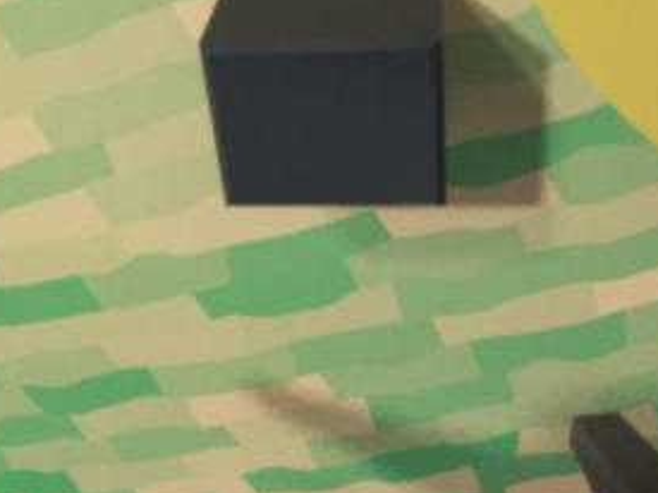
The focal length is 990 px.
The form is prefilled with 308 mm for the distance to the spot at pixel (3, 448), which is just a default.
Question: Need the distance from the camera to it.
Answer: 240 mm

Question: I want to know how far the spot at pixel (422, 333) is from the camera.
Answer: 198 mm

